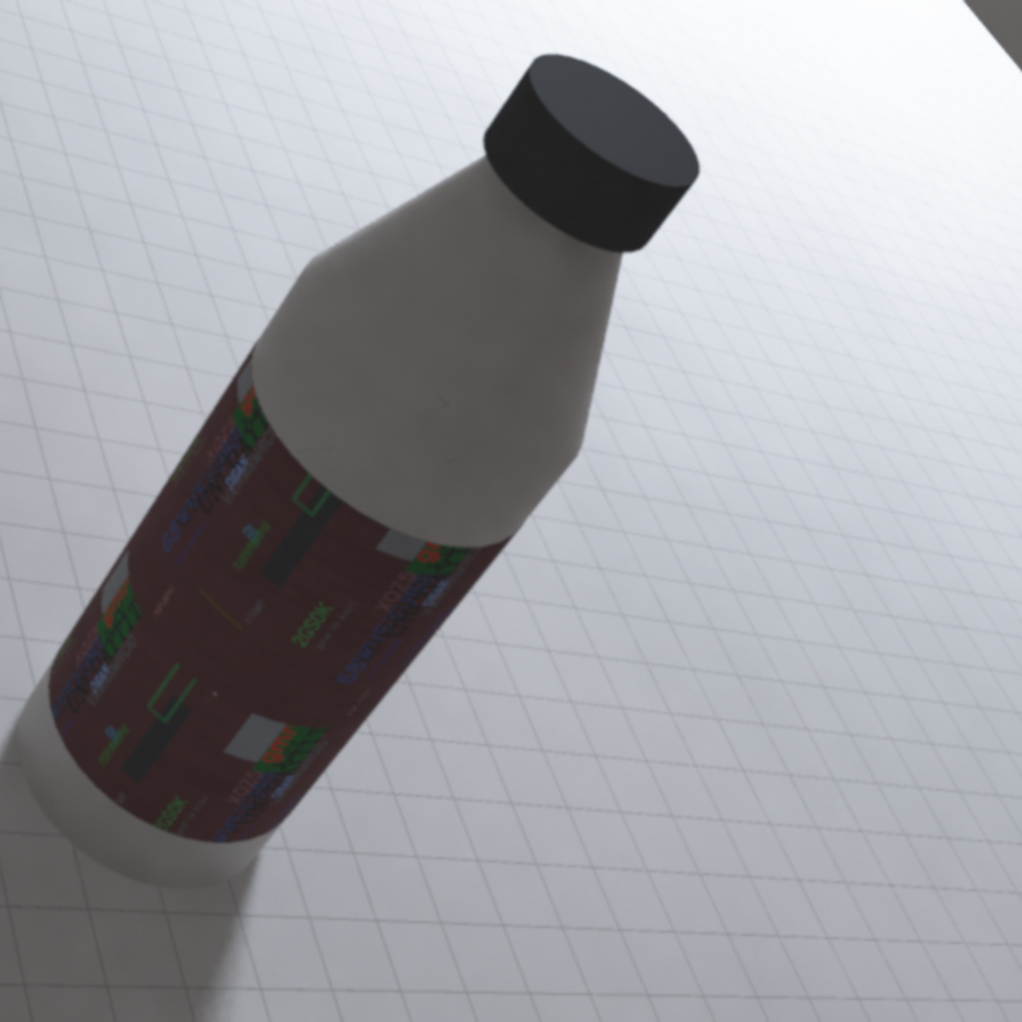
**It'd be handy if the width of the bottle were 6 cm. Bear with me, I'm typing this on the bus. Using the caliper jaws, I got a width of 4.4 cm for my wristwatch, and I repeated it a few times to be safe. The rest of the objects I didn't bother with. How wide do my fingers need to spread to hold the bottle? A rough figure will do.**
approximately 5 cm

